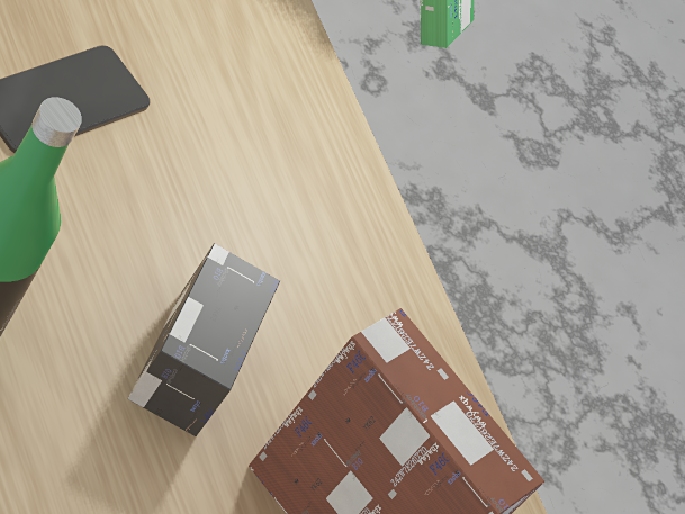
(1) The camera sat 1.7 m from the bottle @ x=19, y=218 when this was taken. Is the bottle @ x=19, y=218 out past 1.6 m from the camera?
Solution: Yes
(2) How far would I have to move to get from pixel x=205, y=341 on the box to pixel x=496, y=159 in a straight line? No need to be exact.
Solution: It comes to 1.8 m.
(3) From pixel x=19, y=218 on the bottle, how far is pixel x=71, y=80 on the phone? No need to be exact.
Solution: I get 0.5 m.
